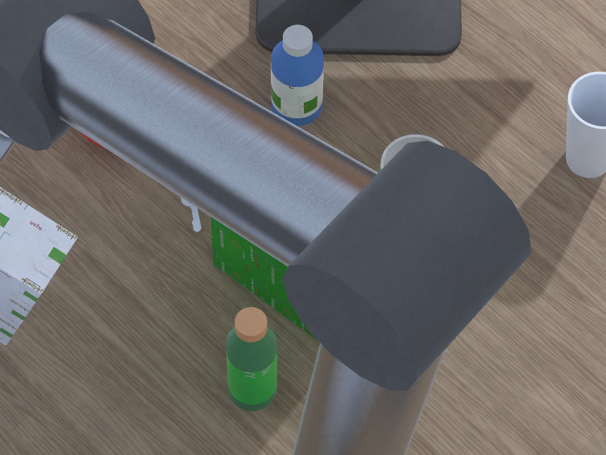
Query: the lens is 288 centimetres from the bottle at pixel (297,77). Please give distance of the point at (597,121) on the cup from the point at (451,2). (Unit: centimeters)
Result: 28 centimetres
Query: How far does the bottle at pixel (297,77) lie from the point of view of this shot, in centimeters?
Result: 288 centimetres
